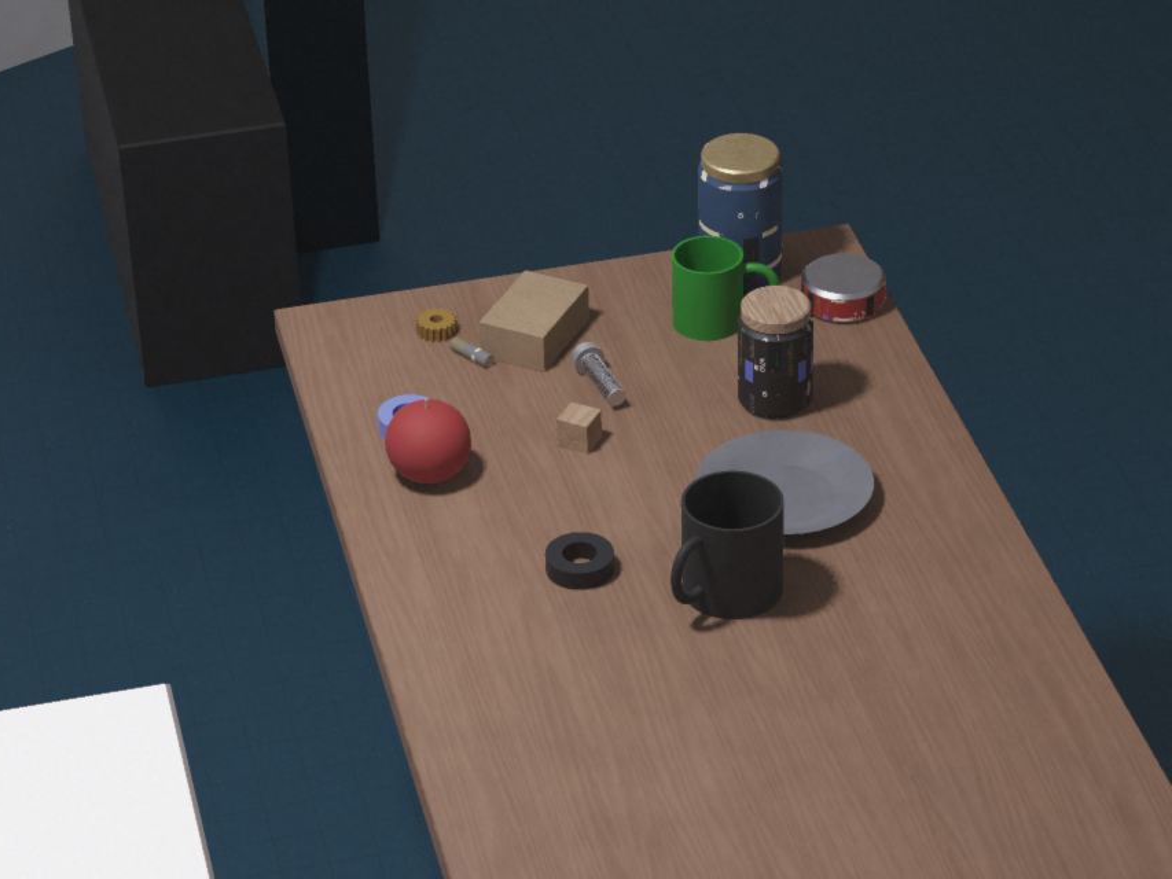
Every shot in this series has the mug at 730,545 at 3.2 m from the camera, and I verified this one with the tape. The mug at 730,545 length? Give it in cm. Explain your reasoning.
Distance ~ 320.0 cm (as stated)
Edges: (726, 618), (728, 471)
Size in the image = sqrt((728 - 726)**2 + (618 - 471)**2) = 147 px
Focal length ~ 3580 px
Real size = distance * size in the image / focal length = 320.0 * 147 / 3580 = 13.1 cm
